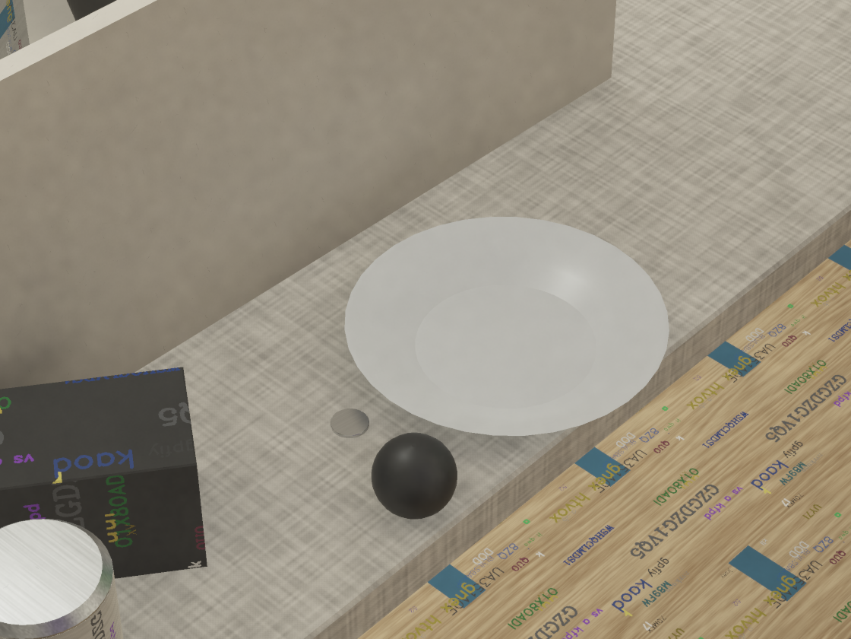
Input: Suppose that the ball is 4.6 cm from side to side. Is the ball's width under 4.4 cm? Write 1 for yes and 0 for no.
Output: 0
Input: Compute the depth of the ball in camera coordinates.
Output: Approximately 118.7 cm
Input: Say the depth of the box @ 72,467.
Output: Approximately 114.1 cm
